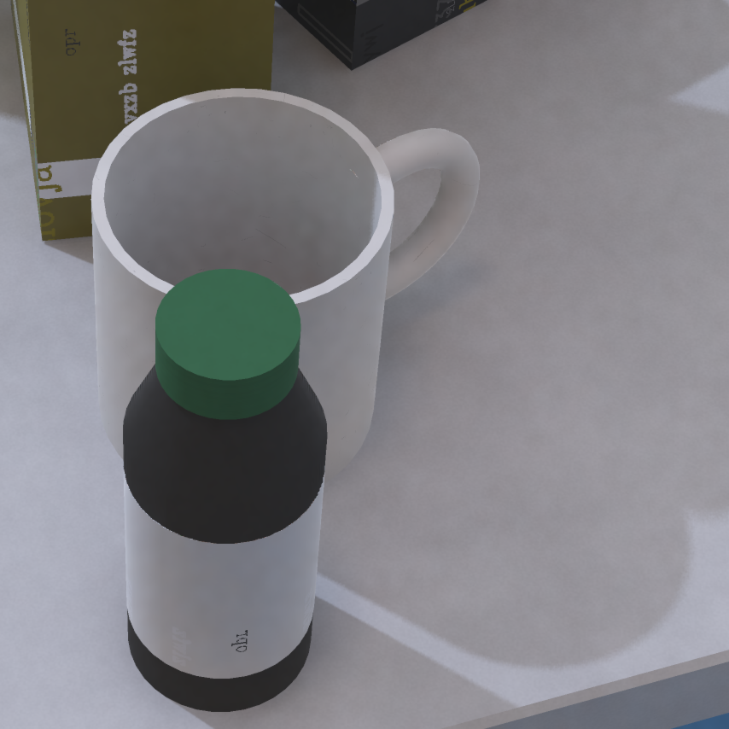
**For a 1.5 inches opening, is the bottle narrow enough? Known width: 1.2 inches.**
yes

